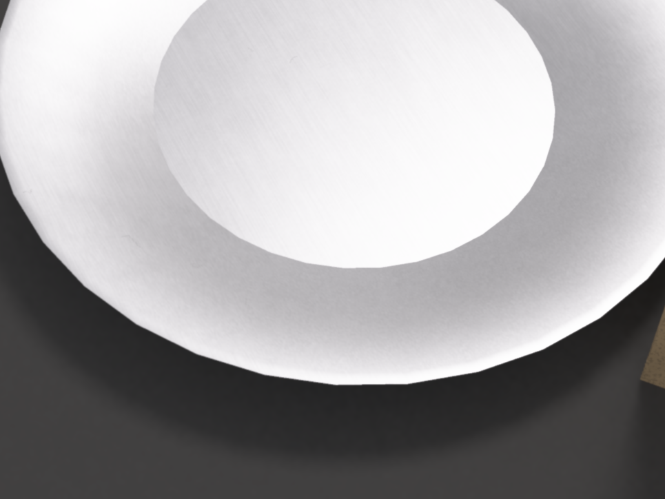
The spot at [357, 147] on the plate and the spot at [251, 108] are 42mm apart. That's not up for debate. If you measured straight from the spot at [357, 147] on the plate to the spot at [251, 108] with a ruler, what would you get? 42mm.
